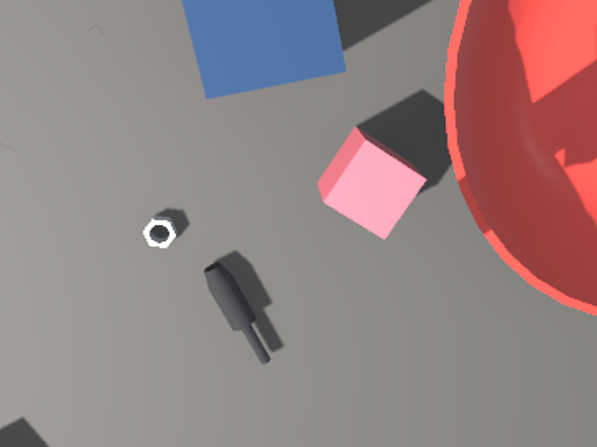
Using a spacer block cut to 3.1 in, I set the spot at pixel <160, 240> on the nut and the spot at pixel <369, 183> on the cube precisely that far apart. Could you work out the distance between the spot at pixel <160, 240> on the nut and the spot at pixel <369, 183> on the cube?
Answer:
The spot at pixel <160, 240> on the nut and the spot at pixel <369, 183> on the cube are 3.1 in apart.
